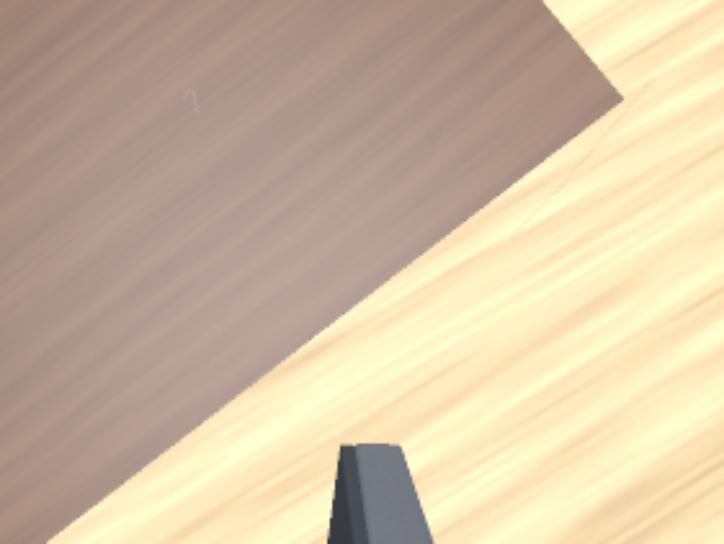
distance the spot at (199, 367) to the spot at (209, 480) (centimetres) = 2.1
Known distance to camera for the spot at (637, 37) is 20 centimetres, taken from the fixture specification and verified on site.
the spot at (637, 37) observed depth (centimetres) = 20
